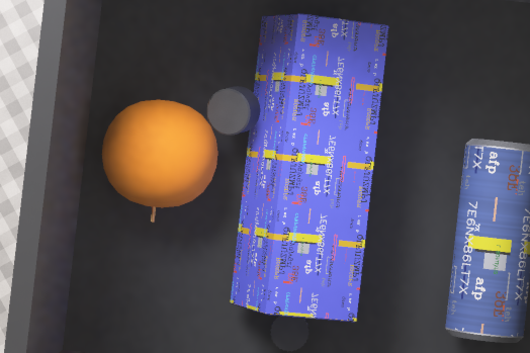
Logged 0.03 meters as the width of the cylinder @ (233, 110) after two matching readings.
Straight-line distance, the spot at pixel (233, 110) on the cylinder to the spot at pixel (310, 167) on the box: 0.06 meters.
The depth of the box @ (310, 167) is 1.22 meters.
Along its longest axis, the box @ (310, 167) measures 0.16 meters.
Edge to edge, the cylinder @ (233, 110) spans 0.03 meters.
